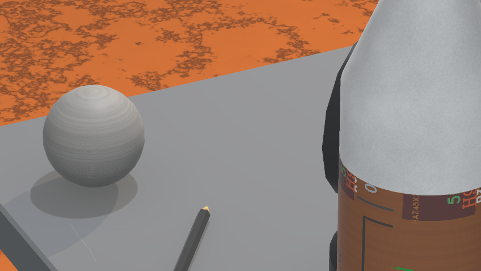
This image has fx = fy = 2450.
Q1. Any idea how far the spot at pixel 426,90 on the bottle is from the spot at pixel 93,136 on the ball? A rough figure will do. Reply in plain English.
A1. Straight line: 0.34 m.

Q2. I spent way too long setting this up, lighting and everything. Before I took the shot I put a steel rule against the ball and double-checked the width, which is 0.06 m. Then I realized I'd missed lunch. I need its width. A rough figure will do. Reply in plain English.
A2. The stated value is 0.06 m.

